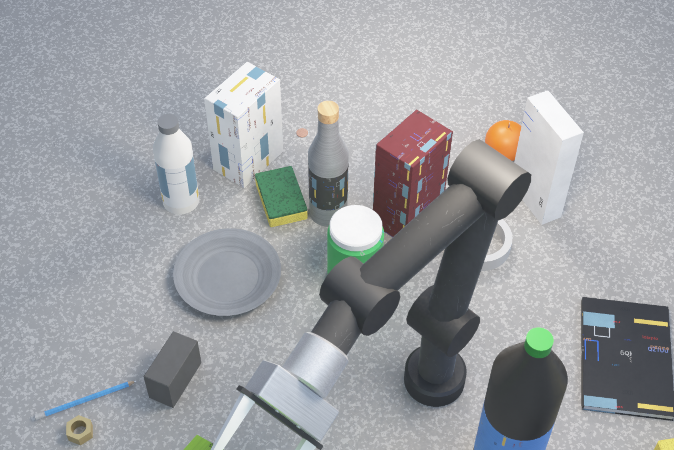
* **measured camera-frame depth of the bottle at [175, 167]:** 1.61m
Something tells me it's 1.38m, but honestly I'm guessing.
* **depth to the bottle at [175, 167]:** 1.61m
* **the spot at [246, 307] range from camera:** 1.57m
